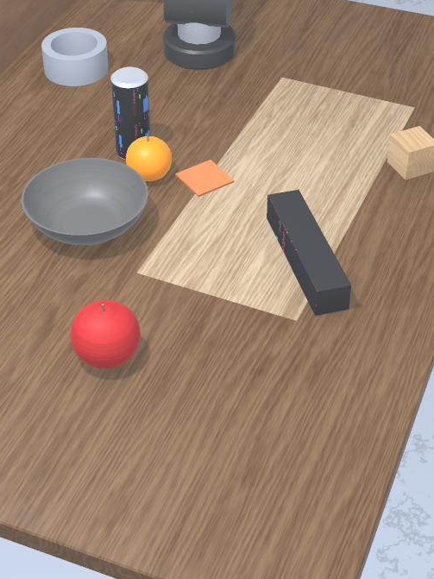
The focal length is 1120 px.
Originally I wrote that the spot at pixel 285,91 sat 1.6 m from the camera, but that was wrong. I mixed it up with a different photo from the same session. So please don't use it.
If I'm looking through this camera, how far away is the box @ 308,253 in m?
1.43 m or so.
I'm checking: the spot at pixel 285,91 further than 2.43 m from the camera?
no
